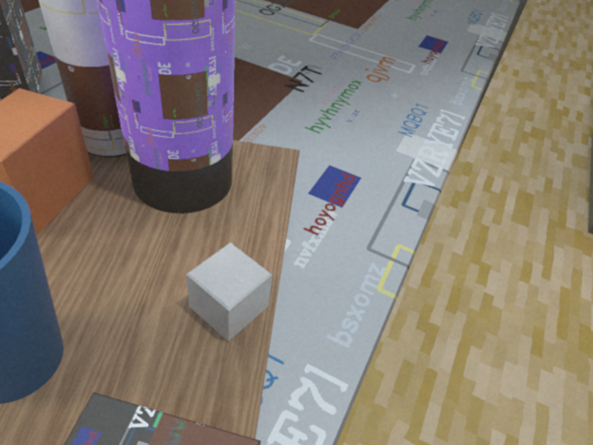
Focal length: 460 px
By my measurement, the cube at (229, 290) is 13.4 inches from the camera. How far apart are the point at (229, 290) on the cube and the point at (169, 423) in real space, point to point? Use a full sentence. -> The vector from the point at (229, 290) on the cube to the point at (169, 423) has a length of 4.8 inches.
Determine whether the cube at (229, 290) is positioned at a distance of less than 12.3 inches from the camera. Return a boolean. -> false
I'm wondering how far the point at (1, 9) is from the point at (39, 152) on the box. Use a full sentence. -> The straight-line distance between the point at (39, 152) on the box and the point at (1, 9) is 7.8 inches.
